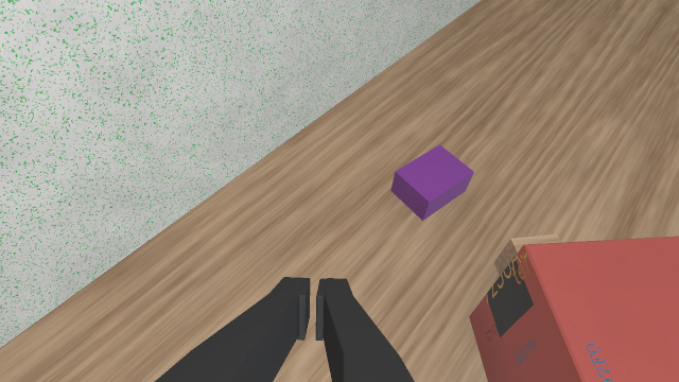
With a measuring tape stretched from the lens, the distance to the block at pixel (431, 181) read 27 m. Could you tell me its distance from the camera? 27 m can't be right. It looks like about 26.8 cm.
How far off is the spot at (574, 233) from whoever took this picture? 27.2 cm.
